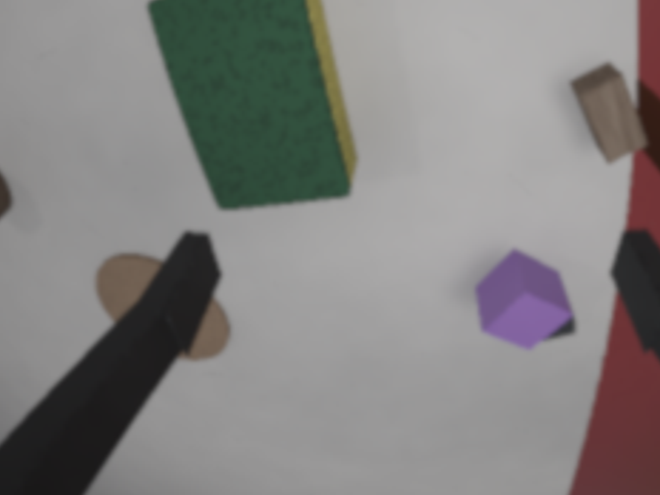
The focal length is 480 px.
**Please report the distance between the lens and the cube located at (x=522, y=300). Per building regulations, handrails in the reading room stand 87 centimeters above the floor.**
22 centimeters

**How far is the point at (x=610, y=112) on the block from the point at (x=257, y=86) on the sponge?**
14.4 centimeters

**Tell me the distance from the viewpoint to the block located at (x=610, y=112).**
16.7 centimeters

